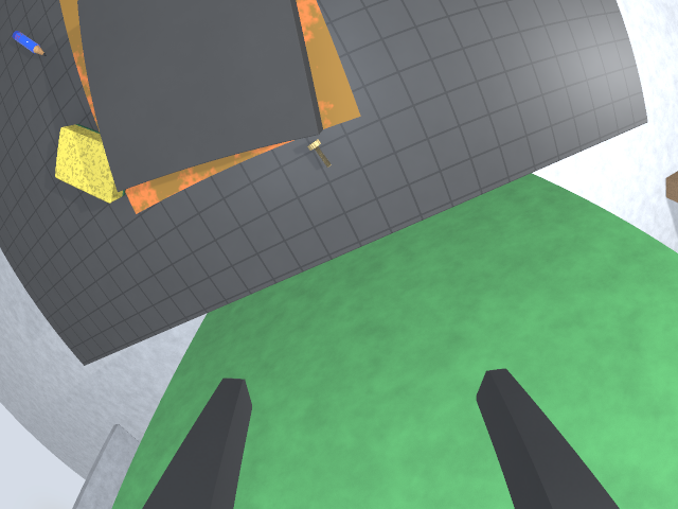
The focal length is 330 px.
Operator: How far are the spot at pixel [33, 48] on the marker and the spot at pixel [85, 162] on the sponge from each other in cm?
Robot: That's roughly 22.7 centimetres.
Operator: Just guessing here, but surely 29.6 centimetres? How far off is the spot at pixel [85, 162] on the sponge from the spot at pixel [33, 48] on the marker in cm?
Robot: Looks like 22.7 centimetres.
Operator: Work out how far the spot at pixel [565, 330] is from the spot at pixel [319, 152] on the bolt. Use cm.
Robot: approx 41.4 centimetres
